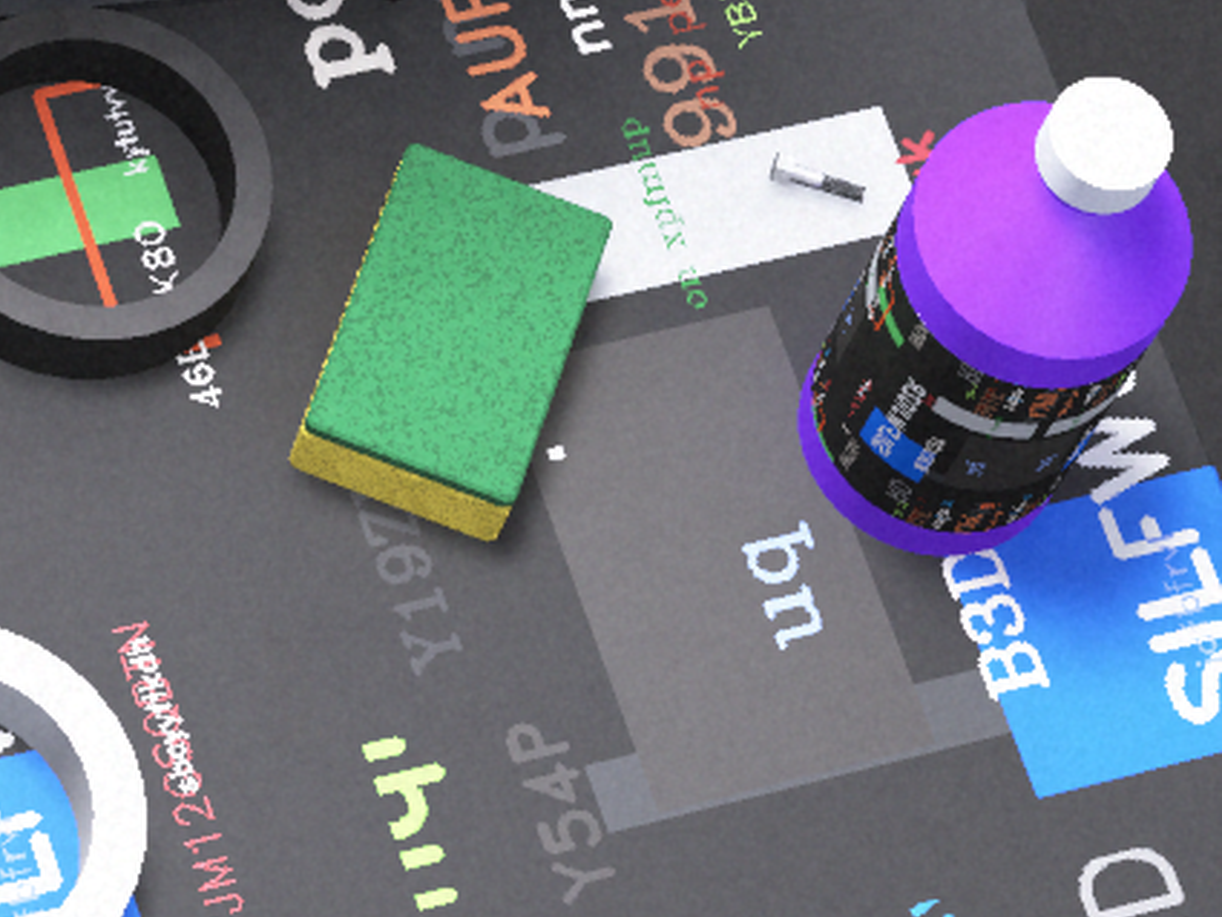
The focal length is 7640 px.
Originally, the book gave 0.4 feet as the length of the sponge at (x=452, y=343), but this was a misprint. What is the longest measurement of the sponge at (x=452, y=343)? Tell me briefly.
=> close to 0.3 feet
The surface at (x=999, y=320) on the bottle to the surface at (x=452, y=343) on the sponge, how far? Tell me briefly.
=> Around 0.5 feet, point to point.
